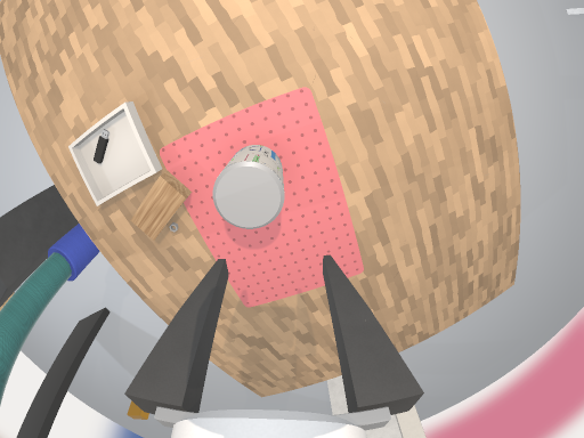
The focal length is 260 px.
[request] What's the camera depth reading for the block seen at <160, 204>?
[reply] Looks like 33.5cm.
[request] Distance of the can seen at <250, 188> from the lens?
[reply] Maybe 24.9cm.
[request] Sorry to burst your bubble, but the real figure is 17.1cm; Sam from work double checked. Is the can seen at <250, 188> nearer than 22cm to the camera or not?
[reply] Yep
